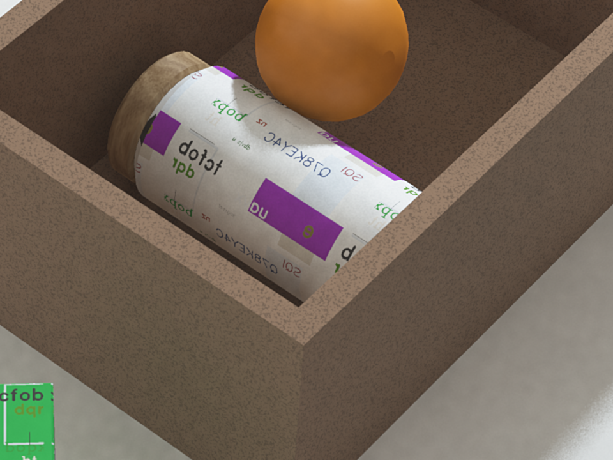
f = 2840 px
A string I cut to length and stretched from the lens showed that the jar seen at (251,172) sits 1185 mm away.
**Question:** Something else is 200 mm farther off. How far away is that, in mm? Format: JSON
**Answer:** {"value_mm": 1385}

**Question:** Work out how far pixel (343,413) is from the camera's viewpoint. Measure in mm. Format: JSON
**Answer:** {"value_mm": 1129}

